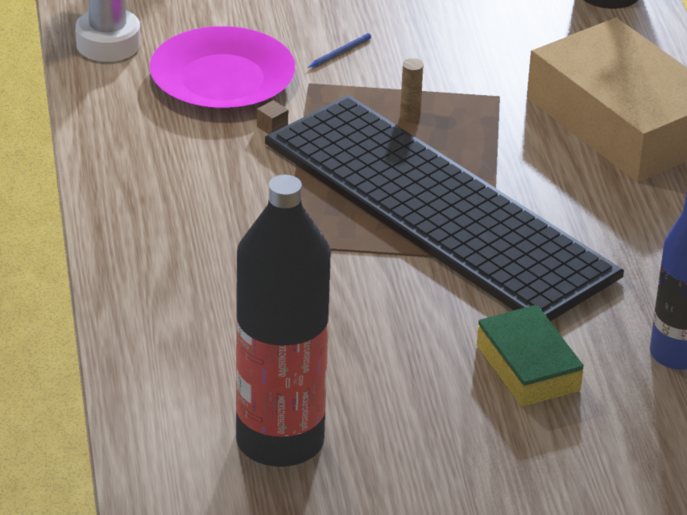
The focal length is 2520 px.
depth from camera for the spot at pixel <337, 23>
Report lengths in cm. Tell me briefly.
Close to 309 cm.
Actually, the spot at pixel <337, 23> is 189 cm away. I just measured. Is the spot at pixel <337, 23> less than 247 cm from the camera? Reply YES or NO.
YES
